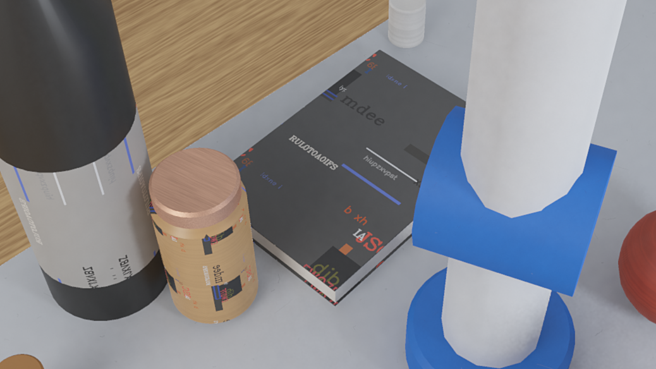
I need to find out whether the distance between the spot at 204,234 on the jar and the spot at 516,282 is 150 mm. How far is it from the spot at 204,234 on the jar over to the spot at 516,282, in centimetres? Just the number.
18.7
